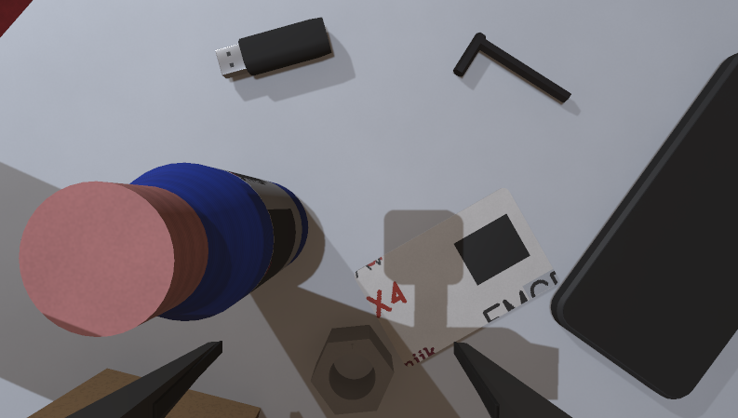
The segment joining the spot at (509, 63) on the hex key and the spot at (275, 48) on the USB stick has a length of 10.9cm.
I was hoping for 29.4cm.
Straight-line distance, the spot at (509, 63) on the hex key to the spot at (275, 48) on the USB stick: 10.9cm.
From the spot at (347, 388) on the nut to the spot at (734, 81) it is 22.6cm.
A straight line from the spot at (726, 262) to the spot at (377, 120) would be 17.4cm long.
